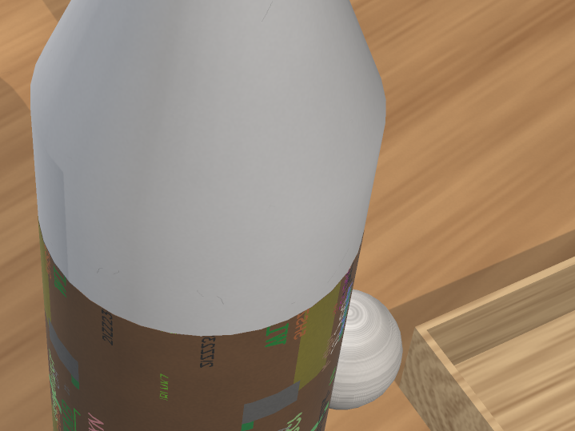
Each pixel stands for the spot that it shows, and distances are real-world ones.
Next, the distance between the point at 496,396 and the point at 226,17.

0.255 m

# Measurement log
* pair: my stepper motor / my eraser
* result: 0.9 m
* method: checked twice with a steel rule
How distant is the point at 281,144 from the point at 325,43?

0.021 m

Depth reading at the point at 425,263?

0.524 m

